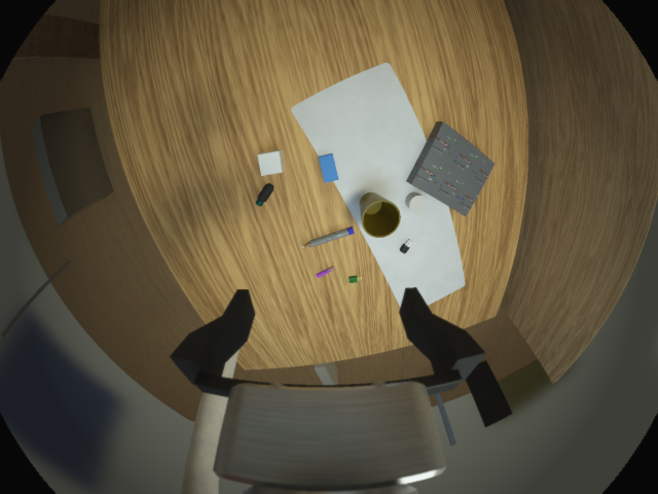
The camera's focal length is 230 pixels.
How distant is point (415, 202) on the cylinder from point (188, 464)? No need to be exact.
~64cm
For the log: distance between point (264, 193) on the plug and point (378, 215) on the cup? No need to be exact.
~23cm
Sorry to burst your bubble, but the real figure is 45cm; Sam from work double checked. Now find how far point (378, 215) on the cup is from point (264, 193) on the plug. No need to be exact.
45cm
